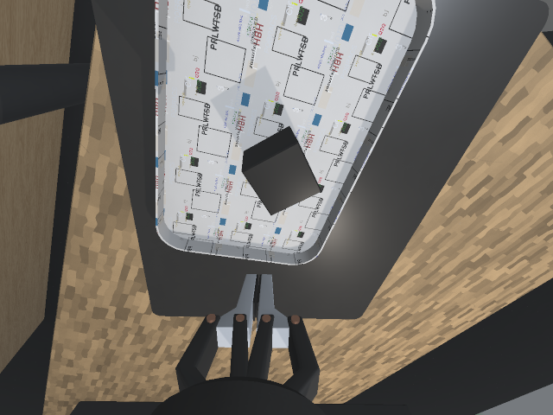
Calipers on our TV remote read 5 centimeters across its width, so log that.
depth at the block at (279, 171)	20 centimeters
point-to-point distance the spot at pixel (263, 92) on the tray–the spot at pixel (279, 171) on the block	8 centimeters
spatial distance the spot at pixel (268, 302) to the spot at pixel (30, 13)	82 centimeters
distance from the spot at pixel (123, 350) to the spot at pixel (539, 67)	73 centimeters
